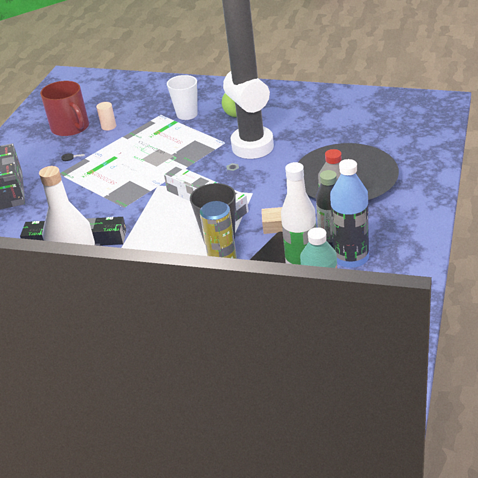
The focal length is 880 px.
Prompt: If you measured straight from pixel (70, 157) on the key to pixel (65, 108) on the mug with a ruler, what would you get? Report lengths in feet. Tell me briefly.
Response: Looks like 0.4 feet.

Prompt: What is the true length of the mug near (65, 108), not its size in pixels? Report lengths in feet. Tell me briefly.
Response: Somewhere around 0.4 feet.

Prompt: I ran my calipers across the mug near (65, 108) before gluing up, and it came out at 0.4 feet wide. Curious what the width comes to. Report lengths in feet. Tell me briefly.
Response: 0.4 feet

